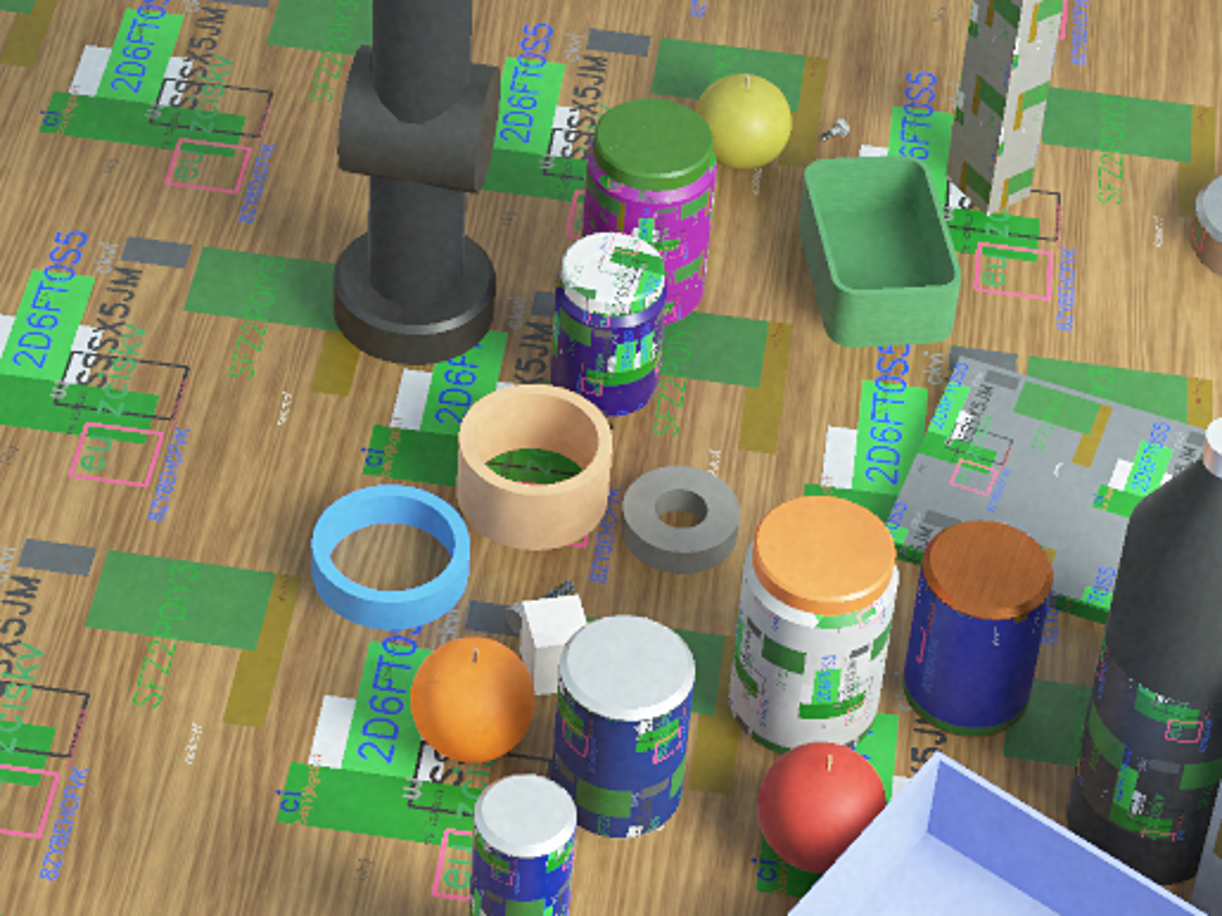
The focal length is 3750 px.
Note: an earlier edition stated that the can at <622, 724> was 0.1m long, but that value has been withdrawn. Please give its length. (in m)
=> Roughly 0.12m at its longest.
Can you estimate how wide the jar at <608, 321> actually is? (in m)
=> That'd be about 0.07m.
